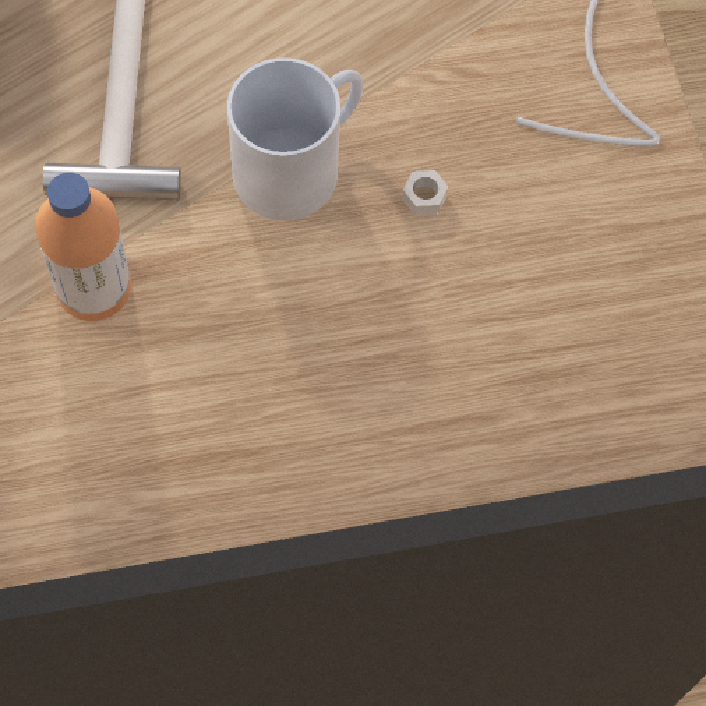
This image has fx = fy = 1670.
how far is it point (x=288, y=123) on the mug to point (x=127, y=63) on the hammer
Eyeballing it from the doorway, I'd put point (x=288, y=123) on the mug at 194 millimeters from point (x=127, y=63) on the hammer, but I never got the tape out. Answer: 145 millimeters
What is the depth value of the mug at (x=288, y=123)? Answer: 1380 millimeters
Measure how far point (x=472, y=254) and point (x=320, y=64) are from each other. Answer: 217 millimeters
